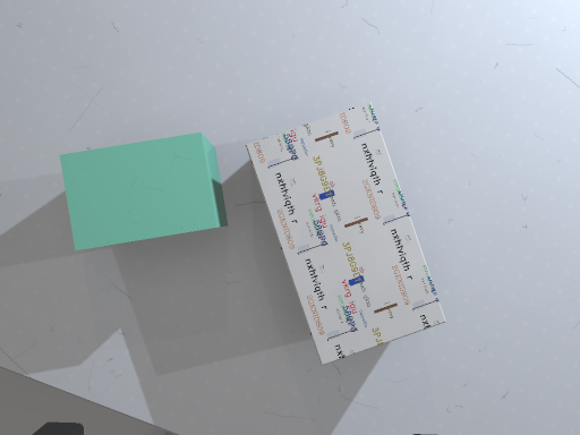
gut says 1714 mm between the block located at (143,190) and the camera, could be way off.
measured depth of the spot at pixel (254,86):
338 mm
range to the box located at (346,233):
275 mm
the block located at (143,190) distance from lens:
275 mm
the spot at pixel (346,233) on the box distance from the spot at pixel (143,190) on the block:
116 mm
